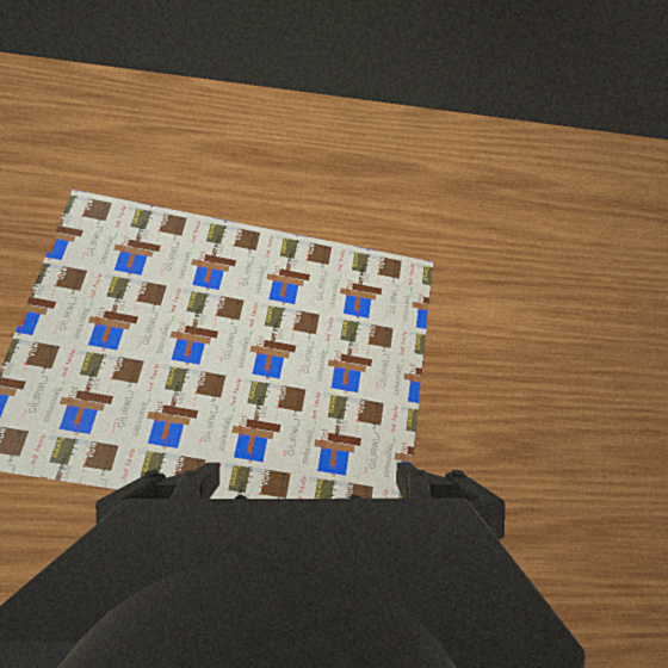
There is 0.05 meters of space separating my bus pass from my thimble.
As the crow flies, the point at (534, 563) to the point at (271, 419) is 0.21 meters.
